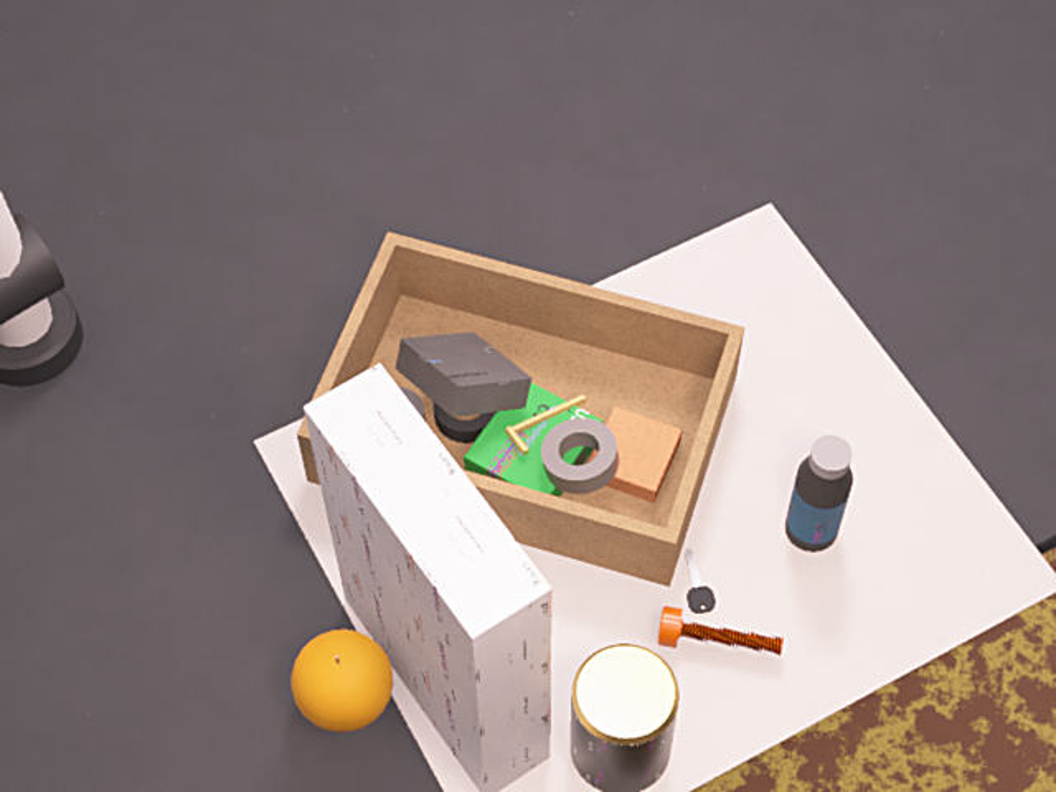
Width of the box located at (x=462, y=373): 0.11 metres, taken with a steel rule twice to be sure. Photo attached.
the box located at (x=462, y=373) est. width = 0.11 metres
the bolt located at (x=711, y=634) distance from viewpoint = 1.71 metres
